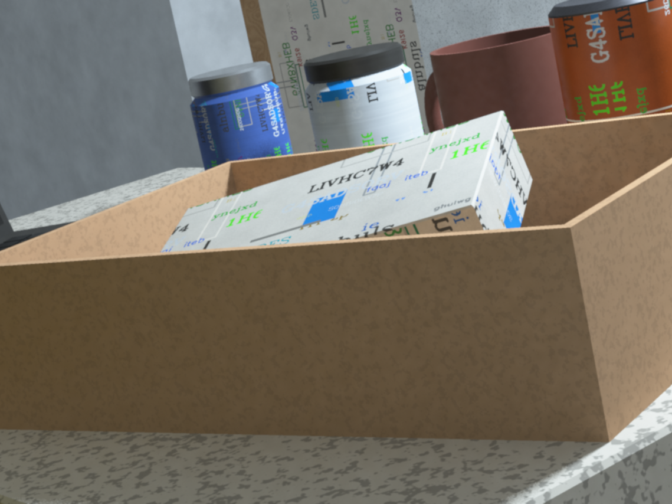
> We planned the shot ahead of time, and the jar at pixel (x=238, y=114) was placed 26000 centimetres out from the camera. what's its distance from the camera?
26000 centimetres can't be right. It looks like about 115.4 centimetres.
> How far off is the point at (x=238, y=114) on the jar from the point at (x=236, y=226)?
Straight line: 47.8 centimetres.
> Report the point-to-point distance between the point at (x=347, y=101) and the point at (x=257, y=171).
Looks like 24.3 centimetres.
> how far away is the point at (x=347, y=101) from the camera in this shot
105.8 centimetres or so.
